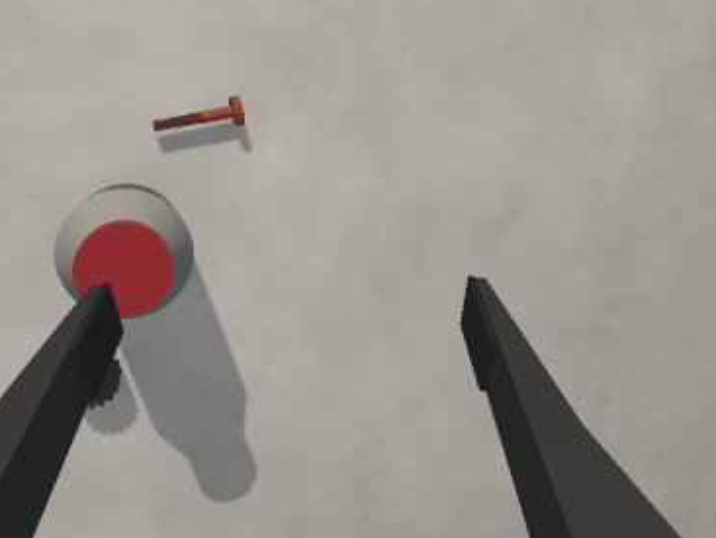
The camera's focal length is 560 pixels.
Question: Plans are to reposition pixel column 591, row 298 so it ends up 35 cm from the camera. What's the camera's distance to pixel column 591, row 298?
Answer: 38.6 cm

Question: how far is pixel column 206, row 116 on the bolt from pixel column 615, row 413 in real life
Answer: 34.7 cm

